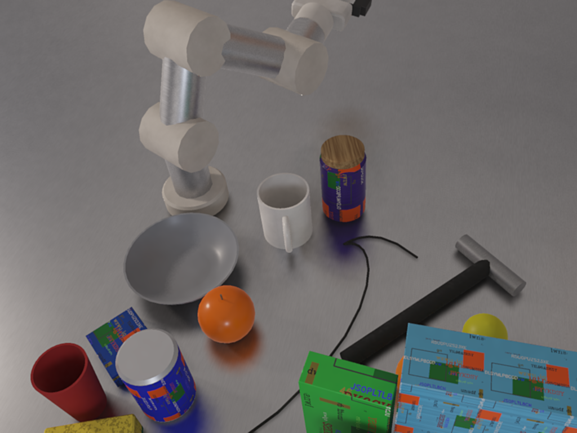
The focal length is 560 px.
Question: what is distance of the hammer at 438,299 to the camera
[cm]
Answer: 76.9 cm

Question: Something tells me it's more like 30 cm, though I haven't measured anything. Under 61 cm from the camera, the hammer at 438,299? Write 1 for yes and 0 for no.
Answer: 0

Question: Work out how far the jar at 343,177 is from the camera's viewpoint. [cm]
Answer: 83.2 cm

